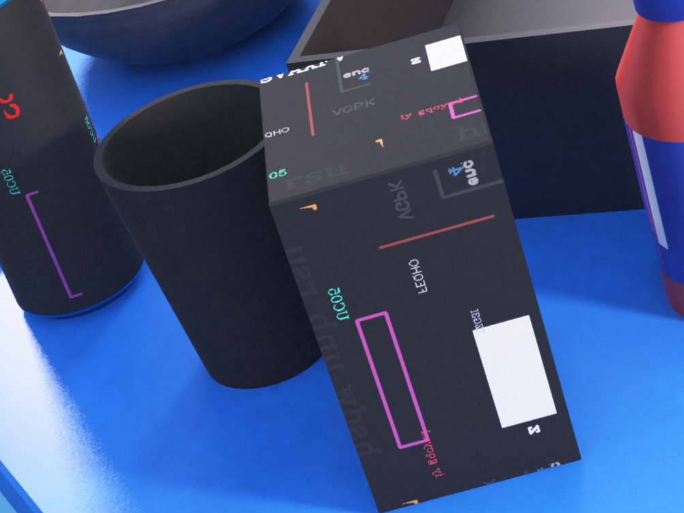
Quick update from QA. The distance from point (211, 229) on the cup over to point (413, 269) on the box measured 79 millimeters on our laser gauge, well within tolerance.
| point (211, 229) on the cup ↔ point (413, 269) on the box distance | 79 millimeters. |
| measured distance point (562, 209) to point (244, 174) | 112 millimeters. |
